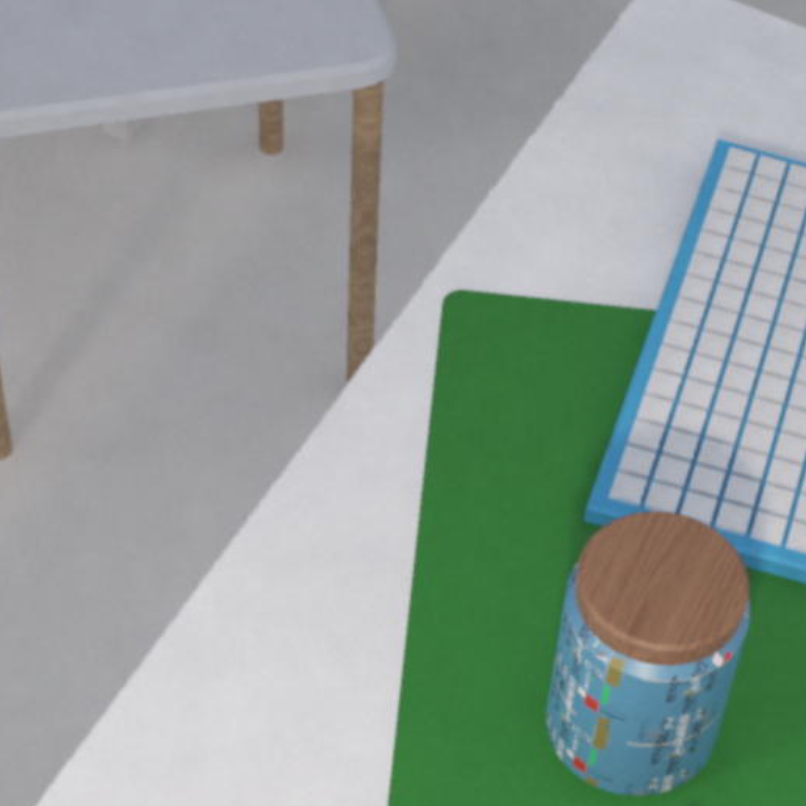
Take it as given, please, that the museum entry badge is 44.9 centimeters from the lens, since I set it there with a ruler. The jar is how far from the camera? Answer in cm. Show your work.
Actual span: about 7.9 cm
Edge pixels: (559, 638), (735, 668)
Span in the image = sqrt((735 - 559)^2 + (668 - 638)^2) = 179 px
Focal length: about 2130 px
Depth = focal length * actual span / span in the image = 2130 * 7.9 / 179 = 94.0 cm
